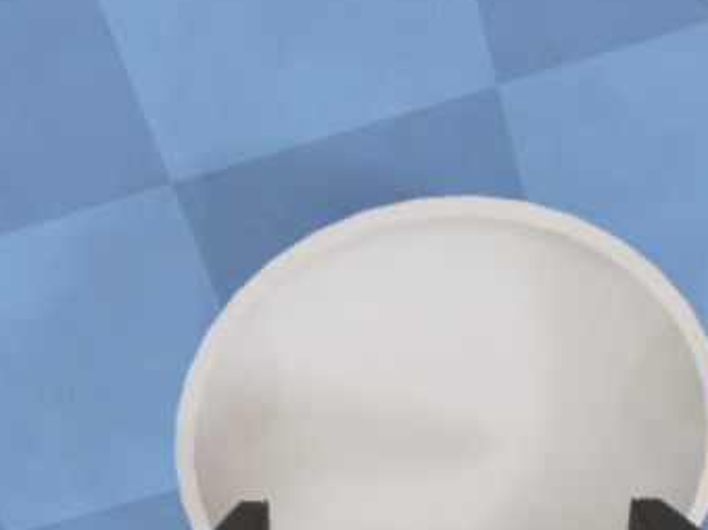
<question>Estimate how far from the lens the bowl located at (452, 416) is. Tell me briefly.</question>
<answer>5.7in, roughly.</answer>
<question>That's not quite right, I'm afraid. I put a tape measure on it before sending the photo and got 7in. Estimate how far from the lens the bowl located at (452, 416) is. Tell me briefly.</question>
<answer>7in from the camera.</answer>
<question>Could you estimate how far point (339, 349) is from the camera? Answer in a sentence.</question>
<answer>The camera is 6.8in from point (339, 349).</answer>
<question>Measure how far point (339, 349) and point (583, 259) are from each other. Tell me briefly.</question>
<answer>Straight line: 2.3in.</answer>
